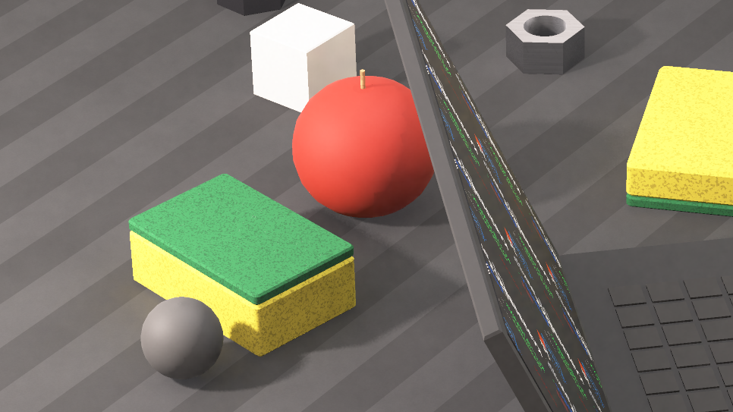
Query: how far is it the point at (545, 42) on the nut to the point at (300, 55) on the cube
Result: The segment joining the point at (545, 42) on the nut and the point at (300, 55) on the cube has a length of 0.14 m.
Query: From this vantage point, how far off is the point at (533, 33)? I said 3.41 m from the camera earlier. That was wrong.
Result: The distance from the camera to the point at (533, 33) is 1.8 m.
